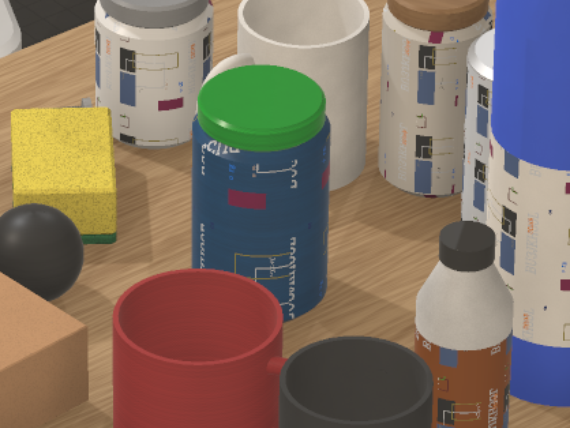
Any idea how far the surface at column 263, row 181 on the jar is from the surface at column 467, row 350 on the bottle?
17 cm
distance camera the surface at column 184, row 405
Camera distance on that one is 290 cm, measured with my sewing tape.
290 cm
